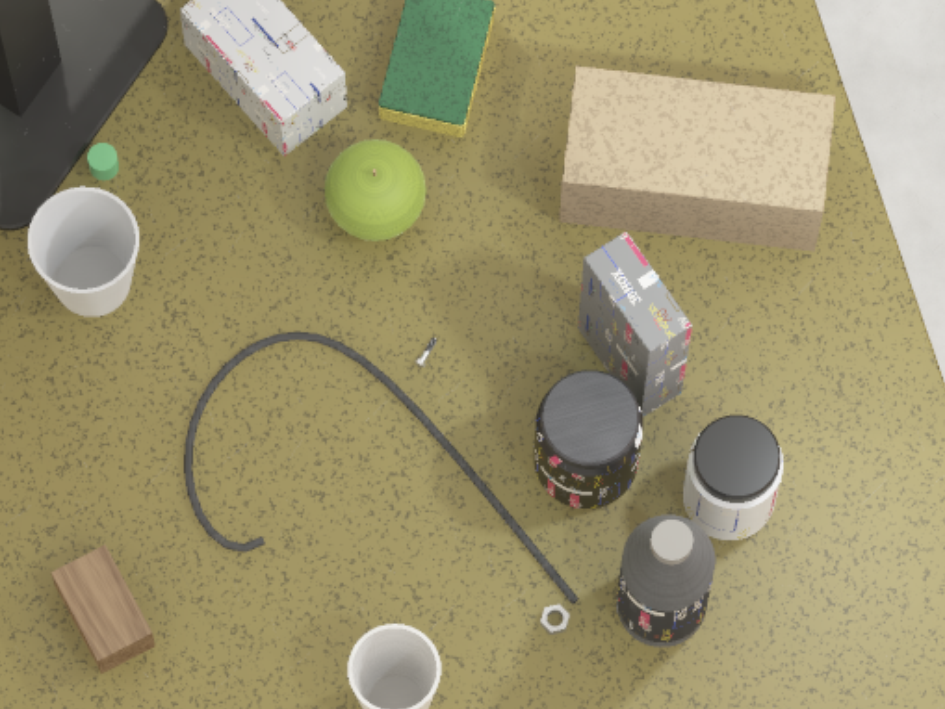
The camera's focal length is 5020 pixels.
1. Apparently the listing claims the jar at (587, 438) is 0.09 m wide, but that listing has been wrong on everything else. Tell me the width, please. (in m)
0.08 m
